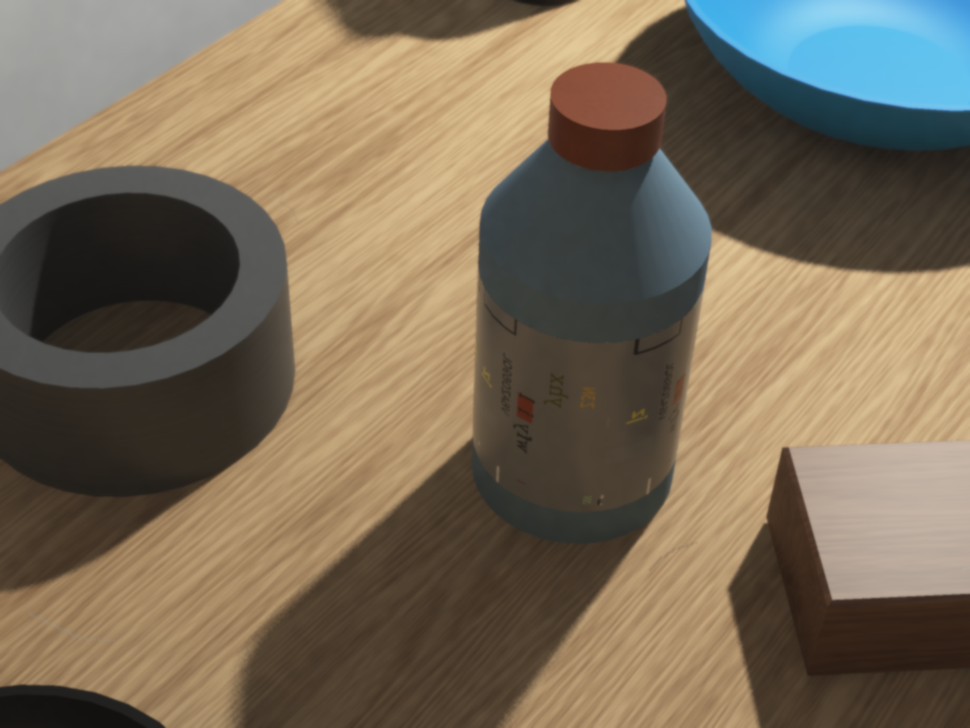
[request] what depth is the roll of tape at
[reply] Approx. 18.6 in
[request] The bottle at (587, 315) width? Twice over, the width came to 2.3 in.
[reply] 2.3 in
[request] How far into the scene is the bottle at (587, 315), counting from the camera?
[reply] Approx. 15.7 in
